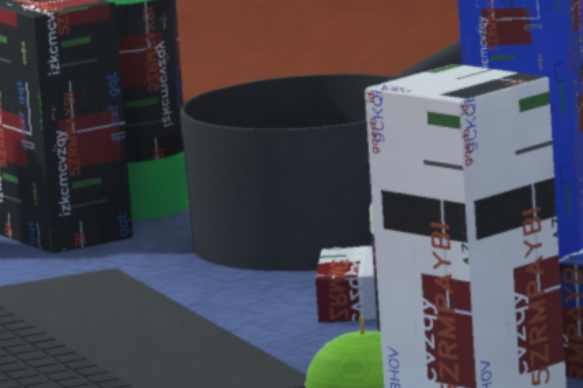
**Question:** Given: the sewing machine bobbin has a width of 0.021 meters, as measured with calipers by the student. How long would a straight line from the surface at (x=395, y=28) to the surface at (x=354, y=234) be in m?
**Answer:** roughly 3.94 meters

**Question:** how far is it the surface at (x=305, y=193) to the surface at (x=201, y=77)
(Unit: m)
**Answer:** roughly 3.72 meters

